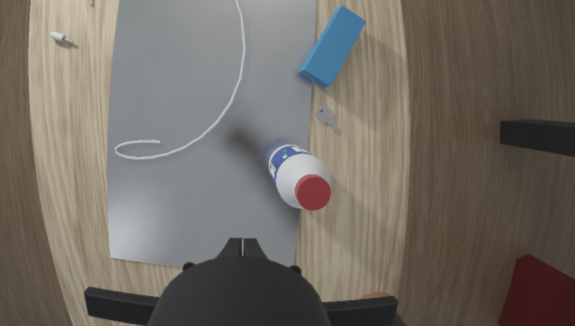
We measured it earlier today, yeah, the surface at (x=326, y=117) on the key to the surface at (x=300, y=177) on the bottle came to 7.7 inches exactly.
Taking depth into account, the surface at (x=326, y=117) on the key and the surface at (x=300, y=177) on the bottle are 7.7 inches apart.
